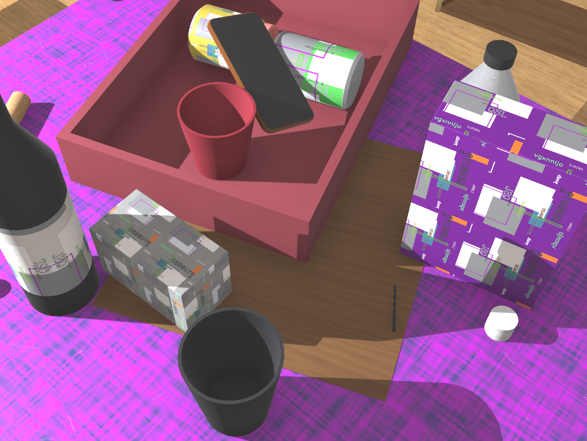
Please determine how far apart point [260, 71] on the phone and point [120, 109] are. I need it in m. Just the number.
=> 0.18
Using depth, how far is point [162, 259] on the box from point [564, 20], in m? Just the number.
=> 1.99
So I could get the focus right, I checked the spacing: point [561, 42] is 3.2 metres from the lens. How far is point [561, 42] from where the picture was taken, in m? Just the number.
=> 3.2
